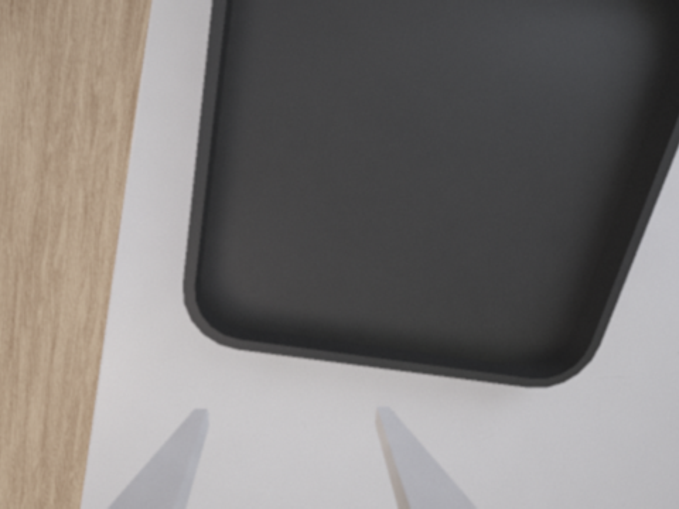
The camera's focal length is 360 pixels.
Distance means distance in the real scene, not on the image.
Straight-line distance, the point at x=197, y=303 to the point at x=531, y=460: 0.26m.
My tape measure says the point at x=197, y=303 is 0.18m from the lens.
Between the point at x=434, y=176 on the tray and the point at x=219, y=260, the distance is 0.122m.
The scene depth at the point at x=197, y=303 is 0.18m.
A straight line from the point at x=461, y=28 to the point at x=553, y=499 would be 0.303m long.
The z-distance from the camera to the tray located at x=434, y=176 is 0.197m.
